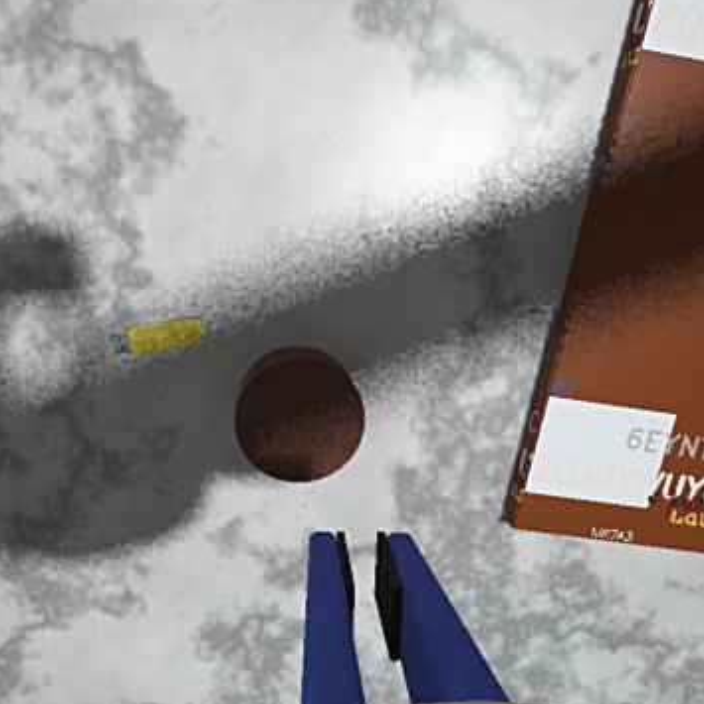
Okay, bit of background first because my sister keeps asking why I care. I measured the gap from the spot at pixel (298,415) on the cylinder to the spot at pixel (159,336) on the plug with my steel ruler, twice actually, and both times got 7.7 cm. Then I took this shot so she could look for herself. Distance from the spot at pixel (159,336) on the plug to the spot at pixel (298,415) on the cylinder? Straight line: 7.7 cm.
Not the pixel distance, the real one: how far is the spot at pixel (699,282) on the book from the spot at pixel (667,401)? Straight line: 6 cm.
